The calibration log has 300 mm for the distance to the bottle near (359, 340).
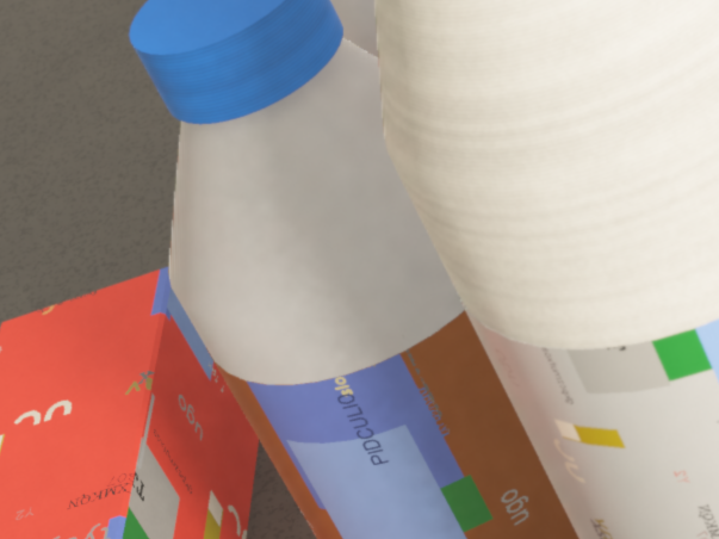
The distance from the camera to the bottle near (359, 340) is 300 mm.
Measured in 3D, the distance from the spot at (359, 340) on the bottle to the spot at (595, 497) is 56 mm.
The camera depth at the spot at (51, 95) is 570 mm.
